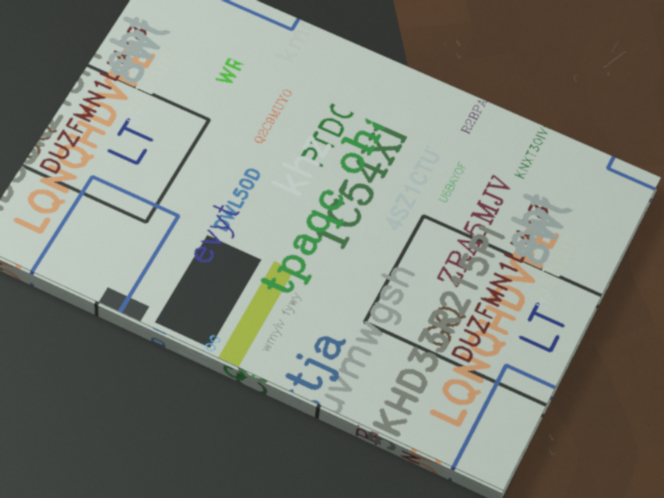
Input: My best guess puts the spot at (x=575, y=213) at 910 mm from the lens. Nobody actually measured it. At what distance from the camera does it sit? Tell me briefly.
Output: Depth: 1112 mm.
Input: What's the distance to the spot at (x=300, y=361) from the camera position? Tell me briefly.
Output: Maybe 1071 mm.
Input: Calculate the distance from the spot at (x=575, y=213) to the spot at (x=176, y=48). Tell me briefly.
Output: Roughly 185 mm.
